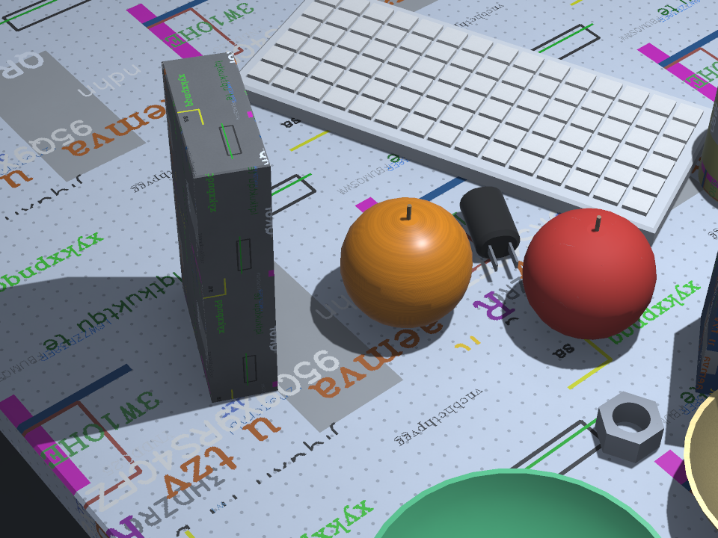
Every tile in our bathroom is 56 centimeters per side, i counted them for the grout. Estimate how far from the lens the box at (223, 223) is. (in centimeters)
77.5 centimeters
